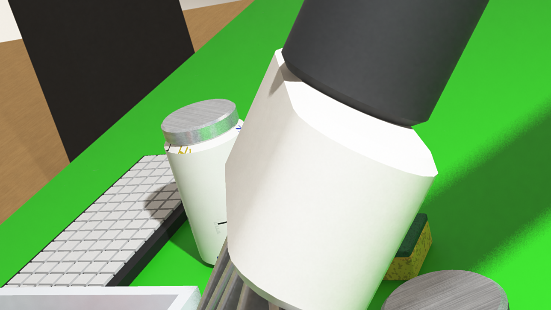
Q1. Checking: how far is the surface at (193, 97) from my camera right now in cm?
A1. 123

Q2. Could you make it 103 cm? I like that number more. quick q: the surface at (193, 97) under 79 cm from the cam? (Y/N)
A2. N.

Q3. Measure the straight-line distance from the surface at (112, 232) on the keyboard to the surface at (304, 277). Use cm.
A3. 65

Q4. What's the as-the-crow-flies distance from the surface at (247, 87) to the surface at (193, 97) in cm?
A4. 8

